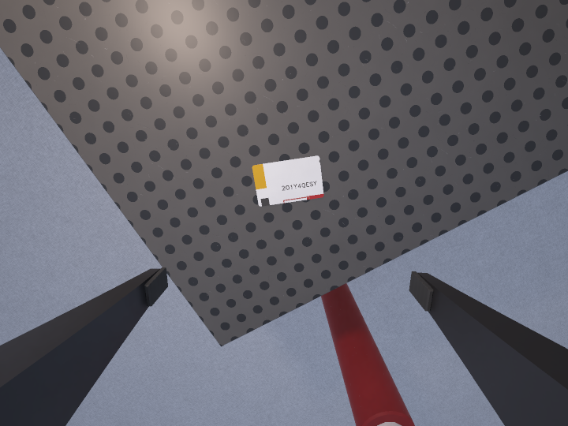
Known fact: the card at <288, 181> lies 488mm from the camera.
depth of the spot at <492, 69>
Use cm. 45
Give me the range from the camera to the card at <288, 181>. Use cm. 48.8
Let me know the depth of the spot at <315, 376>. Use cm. 202.4
